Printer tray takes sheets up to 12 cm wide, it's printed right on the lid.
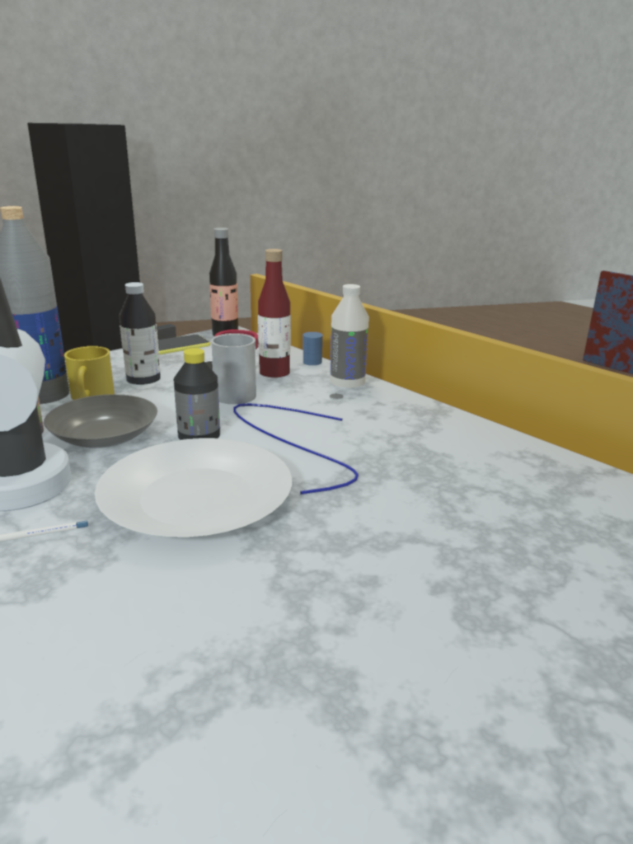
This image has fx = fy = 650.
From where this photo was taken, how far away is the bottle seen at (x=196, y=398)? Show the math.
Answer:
Physical size ≈ 13.2 cm
Edge pixels: (194, 348), (198, 437)
Size in the image = √((198 - 194)² + (437 - 348)²) = 89 px
Depth = focal length · physical size / size in the image = 650 · 13.2 / 89 = 96.4 cm
